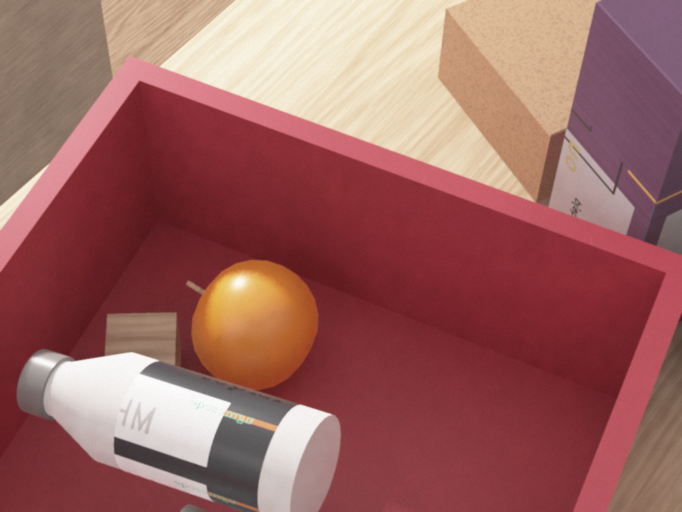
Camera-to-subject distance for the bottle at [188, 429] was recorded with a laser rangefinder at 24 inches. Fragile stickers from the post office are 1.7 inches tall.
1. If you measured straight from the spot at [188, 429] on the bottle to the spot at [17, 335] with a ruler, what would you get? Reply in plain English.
Straight line: 5.1 inches.
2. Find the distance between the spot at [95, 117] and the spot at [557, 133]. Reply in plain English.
9.9 inches
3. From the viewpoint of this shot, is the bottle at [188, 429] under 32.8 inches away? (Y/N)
Y
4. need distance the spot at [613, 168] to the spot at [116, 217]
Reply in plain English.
It comes to 10.2 inches.
